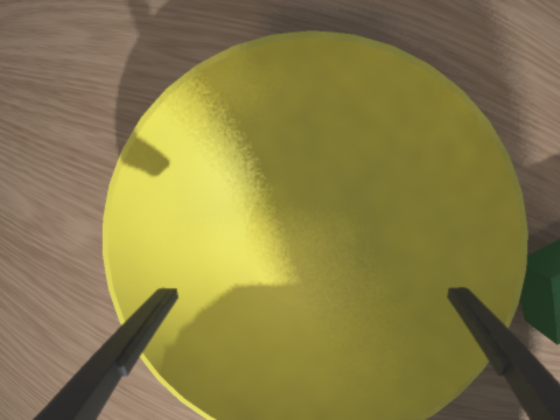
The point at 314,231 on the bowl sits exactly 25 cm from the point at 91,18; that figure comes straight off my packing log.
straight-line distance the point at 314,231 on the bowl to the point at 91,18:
25 cm
